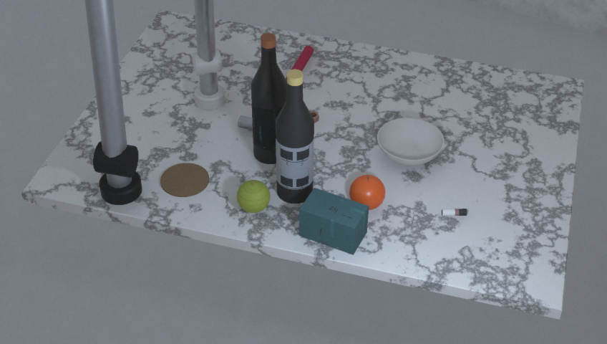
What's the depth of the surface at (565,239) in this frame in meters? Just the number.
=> 1.79
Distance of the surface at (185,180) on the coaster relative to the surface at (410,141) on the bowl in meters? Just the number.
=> 0.51
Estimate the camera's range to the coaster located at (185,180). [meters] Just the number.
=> 1.91
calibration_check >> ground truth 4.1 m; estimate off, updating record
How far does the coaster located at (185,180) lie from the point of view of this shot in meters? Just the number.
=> 4.1
